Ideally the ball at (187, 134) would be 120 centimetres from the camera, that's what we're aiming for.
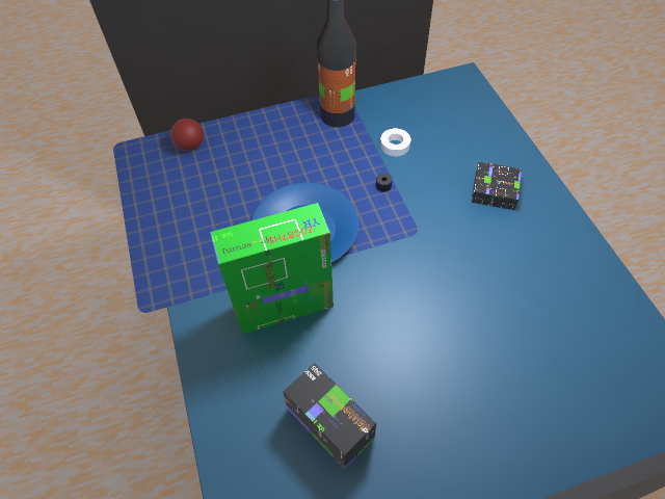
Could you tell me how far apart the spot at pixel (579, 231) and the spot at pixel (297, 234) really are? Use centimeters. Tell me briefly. About 57.6 cm.
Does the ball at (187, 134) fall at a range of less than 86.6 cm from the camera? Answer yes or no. no
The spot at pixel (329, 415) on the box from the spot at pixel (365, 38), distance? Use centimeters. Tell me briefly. Approximately 107.4 cm.
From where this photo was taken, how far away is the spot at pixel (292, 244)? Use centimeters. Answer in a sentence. It's roughly 79.9 cm from the lens.
